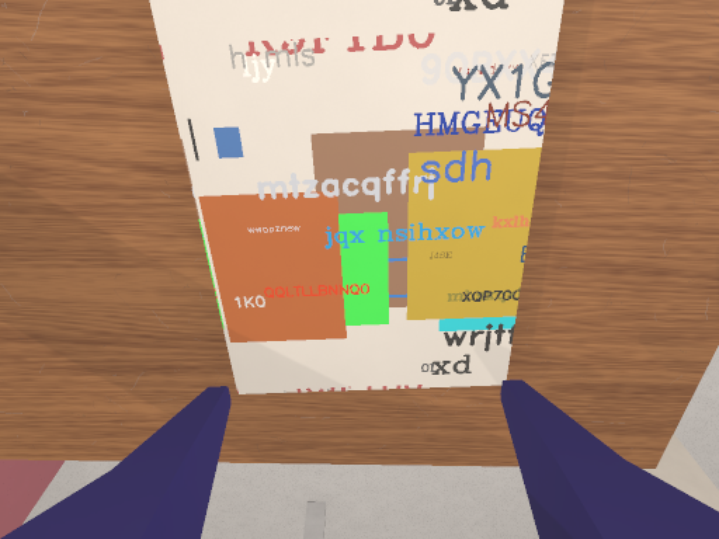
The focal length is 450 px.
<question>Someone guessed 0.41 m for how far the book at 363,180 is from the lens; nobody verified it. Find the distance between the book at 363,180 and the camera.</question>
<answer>0.182 m</answer>
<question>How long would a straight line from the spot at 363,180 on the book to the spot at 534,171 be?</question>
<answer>0.07 m</answer>
